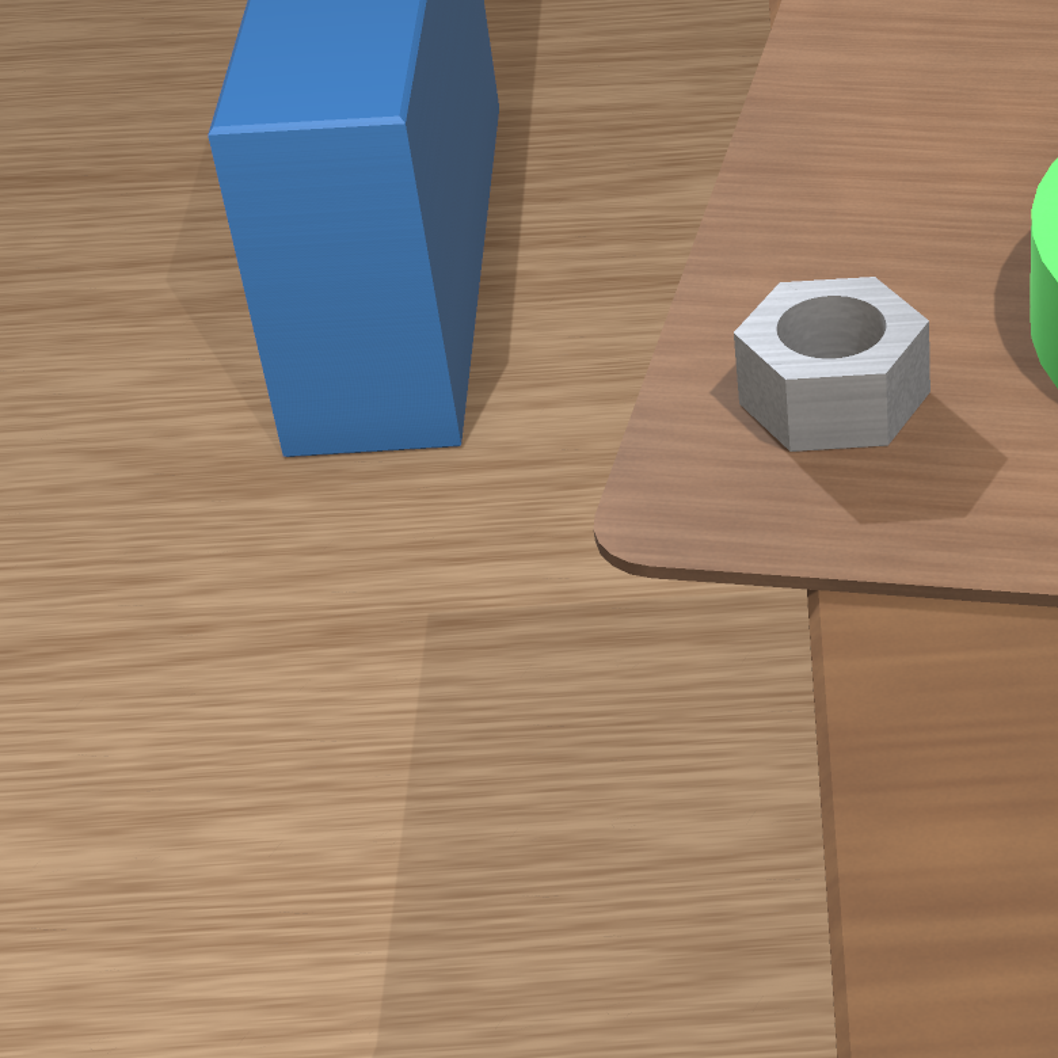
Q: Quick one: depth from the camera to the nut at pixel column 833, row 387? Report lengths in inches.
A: about 17.5 inches
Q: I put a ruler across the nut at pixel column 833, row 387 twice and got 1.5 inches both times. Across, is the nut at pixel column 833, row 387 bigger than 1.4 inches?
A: yes
